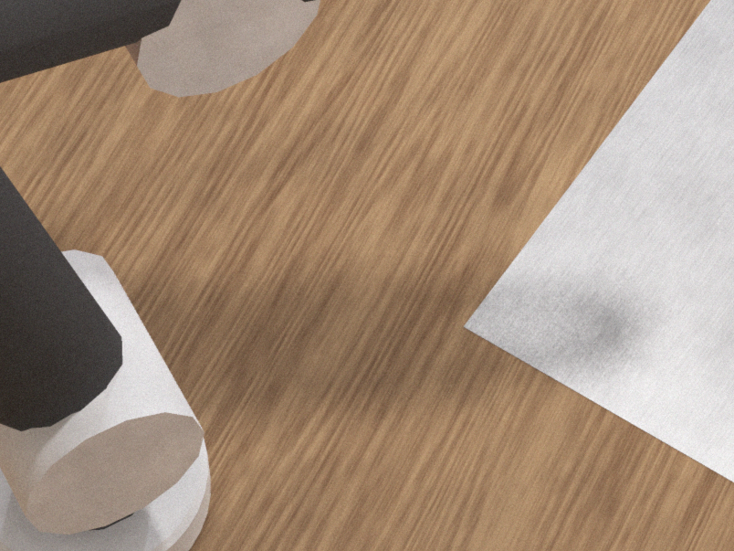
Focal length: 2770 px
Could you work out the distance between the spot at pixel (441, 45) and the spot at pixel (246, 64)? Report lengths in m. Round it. 0.4 metres.
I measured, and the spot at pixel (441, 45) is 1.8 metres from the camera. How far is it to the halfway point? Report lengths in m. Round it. 0.9 metres.
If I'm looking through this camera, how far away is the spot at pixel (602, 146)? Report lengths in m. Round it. 1.8 metres.
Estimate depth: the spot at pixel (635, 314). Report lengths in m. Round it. 1.7 metres.
